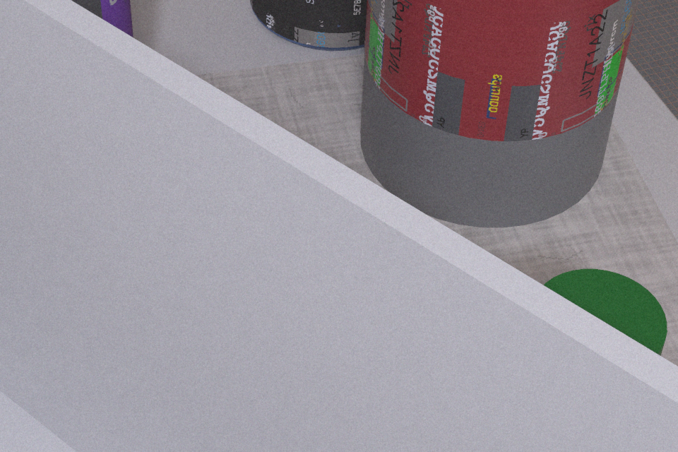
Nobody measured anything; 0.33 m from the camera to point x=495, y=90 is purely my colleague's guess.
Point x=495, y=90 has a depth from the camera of 0.459 m.
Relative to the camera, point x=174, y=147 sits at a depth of 0.298 m.
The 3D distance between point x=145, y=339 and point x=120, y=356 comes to 0.018 m.
